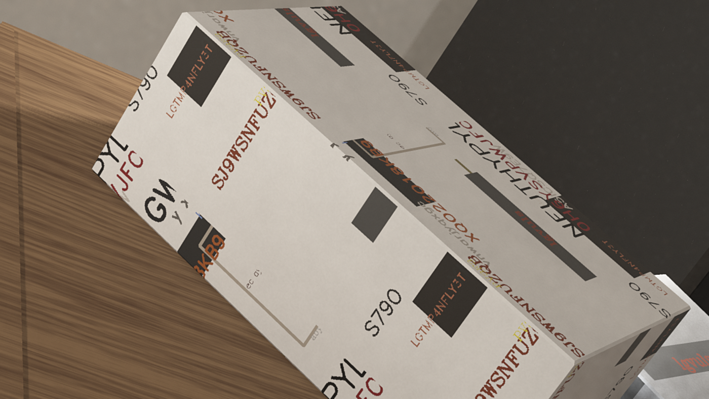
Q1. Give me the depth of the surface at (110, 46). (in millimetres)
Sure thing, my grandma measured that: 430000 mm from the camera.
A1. That 430000 mm doesn't fit this picture. I'd estimate 3418 mm.

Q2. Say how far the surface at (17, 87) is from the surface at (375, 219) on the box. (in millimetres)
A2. Looks like 142 mm.

